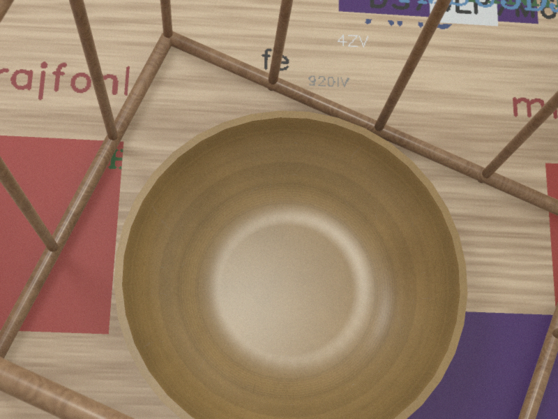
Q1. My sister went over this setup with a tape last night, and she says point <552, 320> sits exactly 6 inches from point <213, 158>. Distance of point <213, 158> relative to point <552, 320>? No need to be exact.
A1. 6 inches

